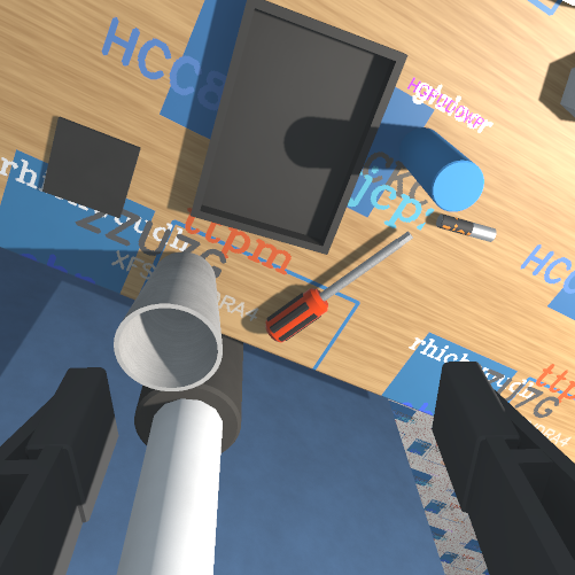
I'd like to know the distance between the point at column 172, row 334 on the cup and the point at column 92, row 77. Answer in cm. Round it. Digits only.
18
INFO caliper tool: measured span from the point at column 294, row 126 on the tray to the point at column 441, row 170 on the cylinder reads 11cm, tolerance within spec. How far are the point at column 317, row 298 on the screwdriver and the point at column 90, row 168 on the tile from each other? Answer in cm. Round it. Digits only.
18
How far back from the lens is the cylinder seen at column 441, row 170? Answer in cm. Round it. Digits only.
31
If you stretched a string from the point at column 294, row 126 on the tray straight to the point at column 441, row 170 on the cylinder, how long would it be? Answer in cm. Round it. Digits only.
11
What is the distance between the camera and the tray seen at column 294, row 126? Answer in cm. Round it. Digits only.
37
